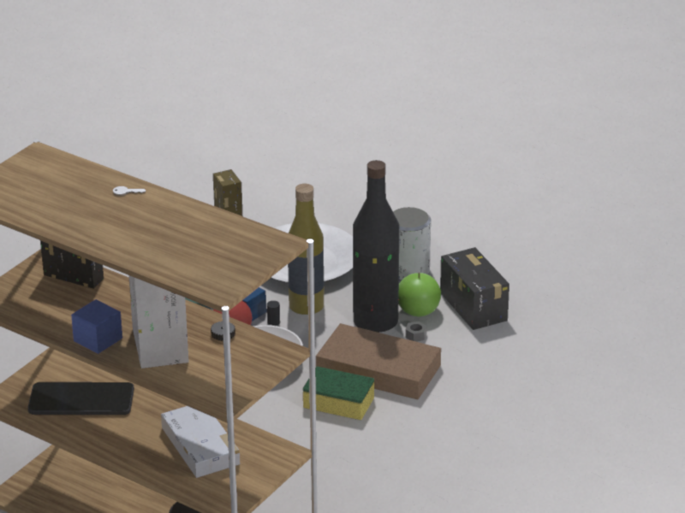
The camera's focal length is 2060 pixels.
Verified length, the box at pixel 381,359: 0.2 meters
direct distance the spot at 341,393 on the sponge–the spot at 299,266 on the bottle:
0.3 meters.
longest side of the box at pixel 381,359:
0.2 meters.
